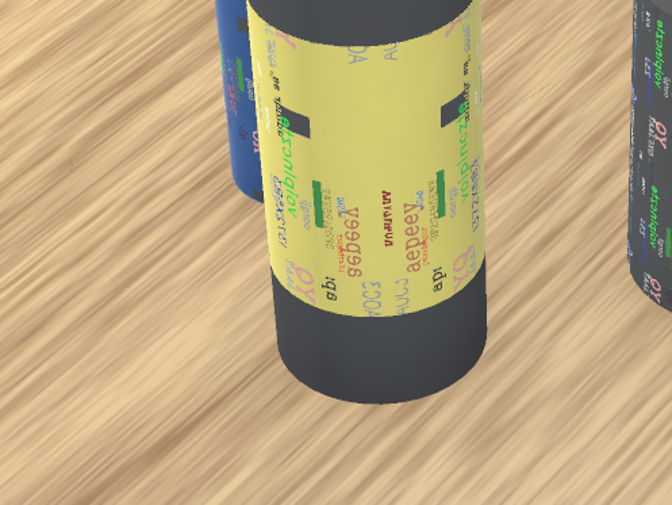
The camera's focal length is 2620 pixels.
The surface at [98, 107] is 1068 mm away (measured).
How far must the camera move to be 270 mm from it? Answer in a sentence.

That comes to 798 mm.

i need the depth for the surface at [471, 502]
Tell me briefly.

878 mm from the camera.

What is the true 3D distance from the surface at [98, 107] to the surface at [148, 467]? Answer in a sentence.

I get 216 mm.

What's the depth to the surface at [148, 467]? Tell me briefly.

900 mm.

